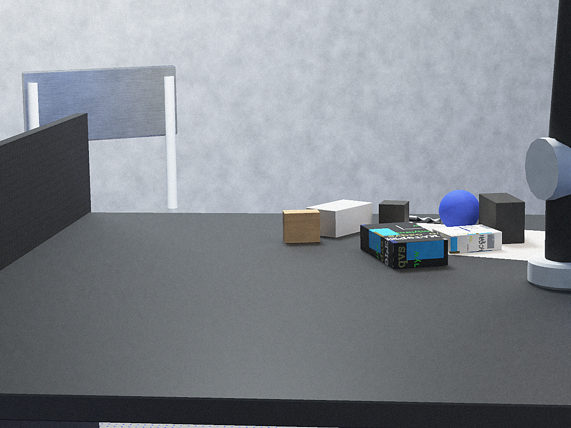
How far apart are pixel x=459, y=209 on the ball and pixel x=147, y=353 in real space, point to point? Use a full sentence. Taking depth into account, pixel x=459, y=209 on the ball and pixel x=147, y=353 are 2.8 ft apart.
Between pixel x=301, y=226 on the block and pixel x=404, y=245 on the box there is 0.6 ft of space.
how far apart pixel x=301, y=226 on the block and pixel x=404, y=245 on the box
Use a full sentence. Measured in 3D, the distance from pixel x=301, y=226 on the block to pixel x=404, y=245 on the box is 0.6 ft.
